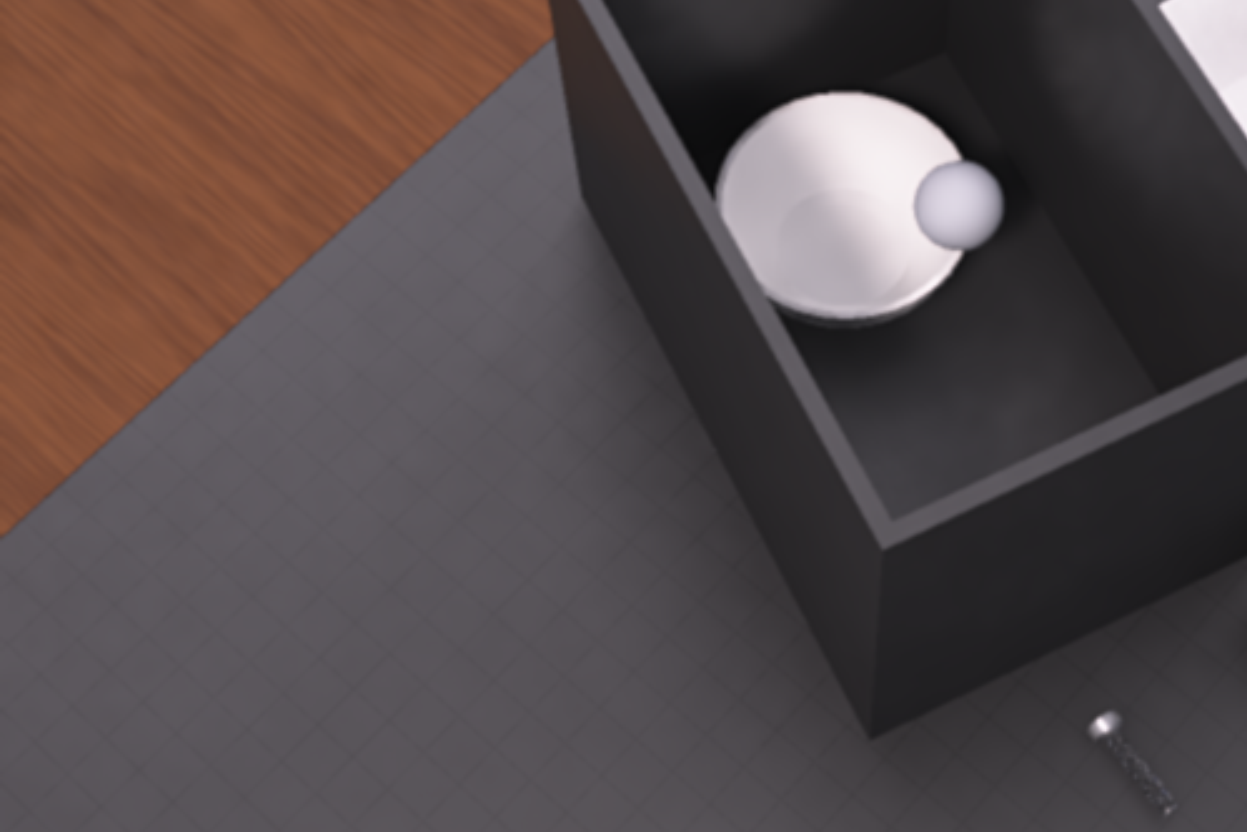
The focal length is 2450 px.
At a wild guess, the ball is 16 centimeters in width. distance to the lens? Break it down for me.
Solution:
Real size ≈ 3.8 cm
Edge pixels: (915, 205), (1002, 205)
Size in pixels = 1002 - 915 = 87 px
Depth = focal length * real size / size in pixels = 2450 * 3.8 / 87 = 107.0 cm
